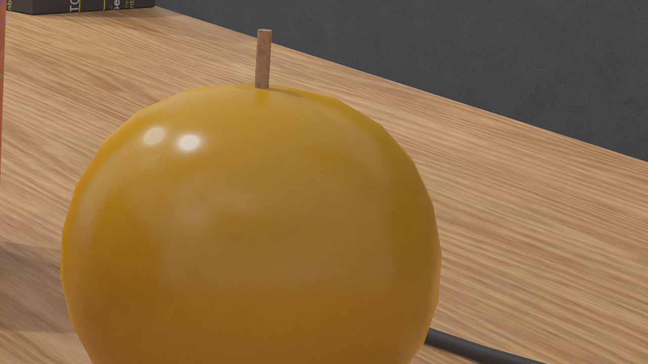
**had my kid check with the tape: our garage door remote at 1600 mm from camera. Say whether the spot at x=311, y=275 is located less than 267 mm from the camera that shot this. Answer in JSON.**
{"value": false}

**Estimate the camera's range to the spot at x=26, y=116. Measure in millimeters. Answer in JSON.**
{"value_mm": 718}

